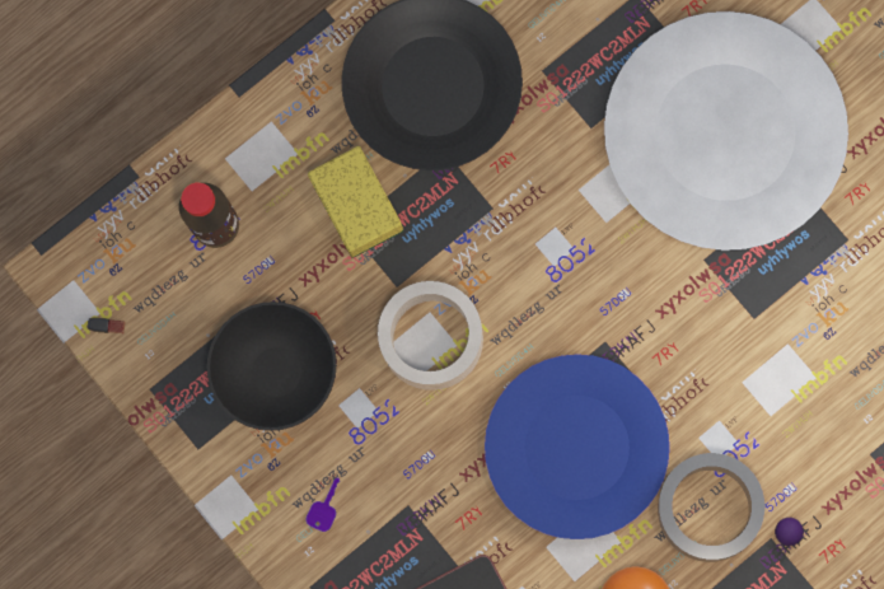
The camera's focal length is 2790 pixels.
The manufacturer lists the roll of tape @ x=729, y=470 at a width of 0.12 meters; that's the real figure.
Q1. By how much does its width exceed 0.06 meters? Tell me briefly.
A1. That would be 0.06 meters.

